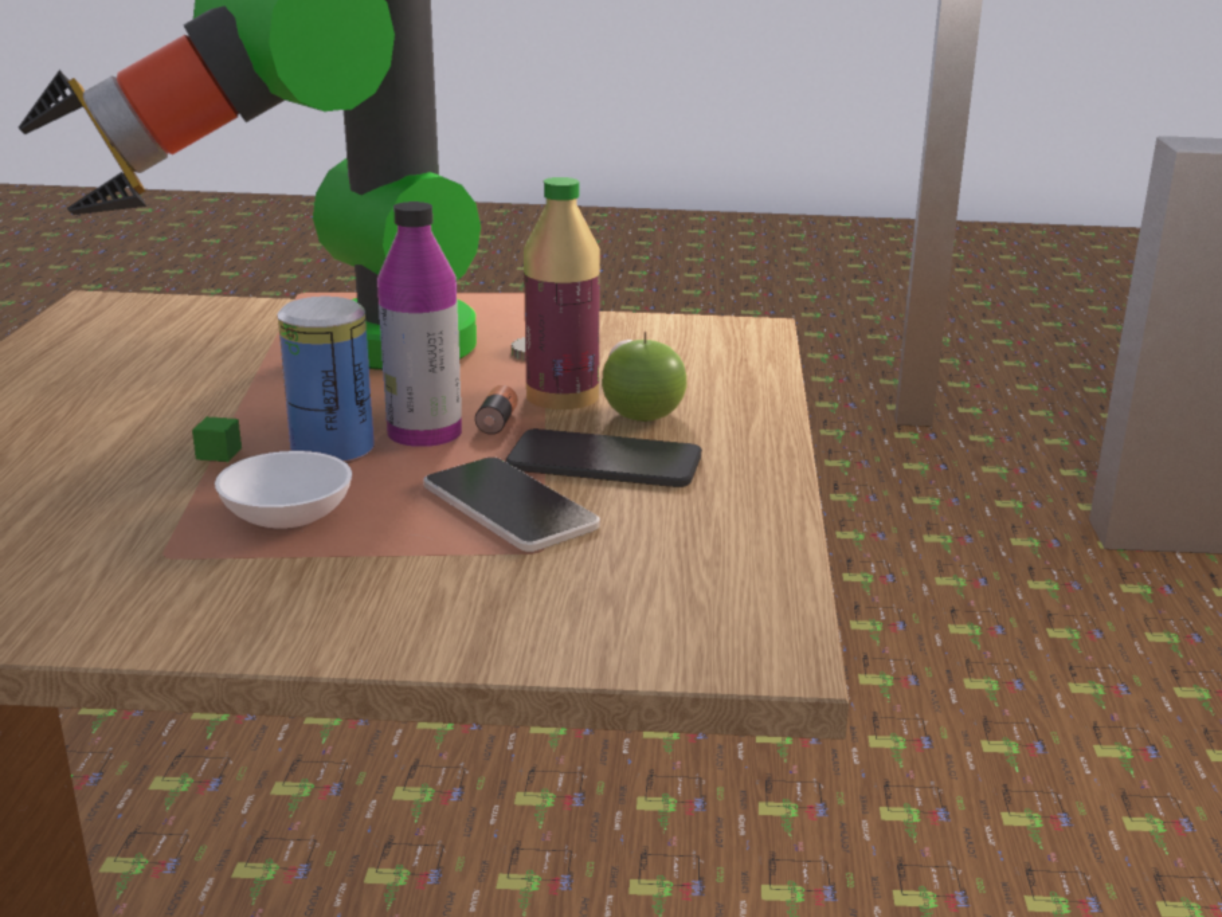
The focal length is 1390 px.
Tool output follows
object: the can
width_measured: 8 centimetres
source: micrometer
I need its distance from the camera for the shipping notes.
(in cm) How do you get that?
Physical size = 8.0 cm (as stated)
Opposite edges: (283, 383), (368, 377)
Apparent size = √((368 − 283)² + (383 − 377)²) = 85 px
Distance from the camera = focal length × physical size ÷ apparent size = 1390 × 8.0 ÷ 85 = 130.8 cm
